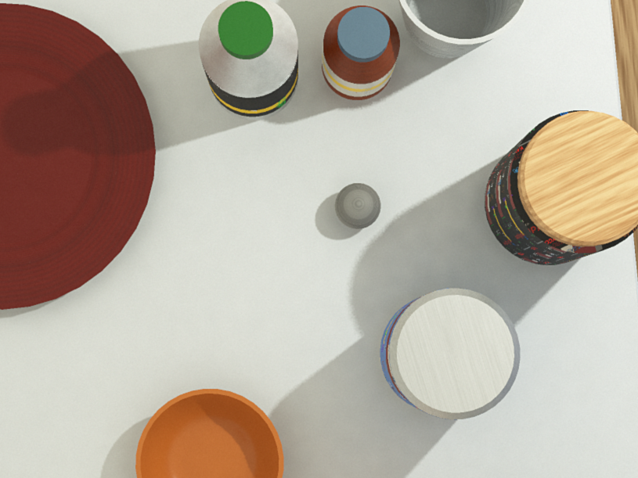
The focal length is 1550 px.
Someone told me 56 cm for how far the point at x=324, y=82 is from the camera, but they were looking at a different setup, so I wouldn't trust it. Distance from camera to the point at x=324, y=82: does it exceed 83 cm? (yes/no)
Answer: Yes.
